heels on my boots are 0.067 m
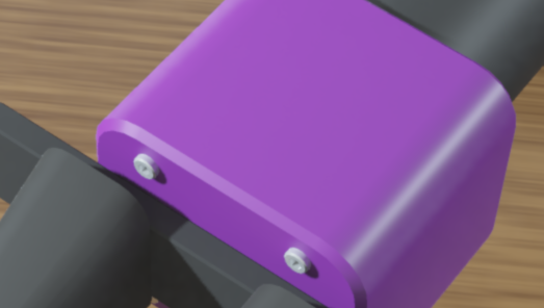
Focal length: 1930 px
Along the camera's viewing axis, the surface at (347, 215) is 0.34 m out.
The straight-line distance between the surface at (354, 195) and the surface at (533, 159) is 0.218 m.
